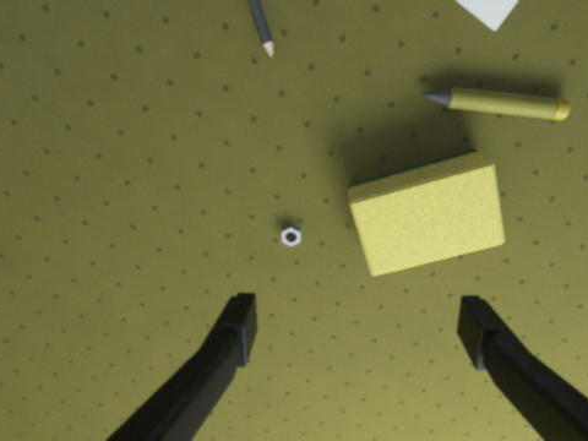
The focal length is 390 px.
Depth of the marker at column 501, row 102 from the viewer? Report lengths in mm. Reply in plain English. I'd say 222 millimetres.
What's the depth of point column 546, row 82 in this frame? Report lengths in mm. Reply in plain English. 226 millimetres, roughly.
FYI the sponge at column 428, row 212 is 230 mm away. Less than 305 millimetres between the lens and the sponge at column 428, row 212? Yes
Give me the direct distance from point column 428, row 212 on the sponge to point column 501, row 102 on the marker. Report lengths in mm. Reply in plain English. I get 76 millimetres.
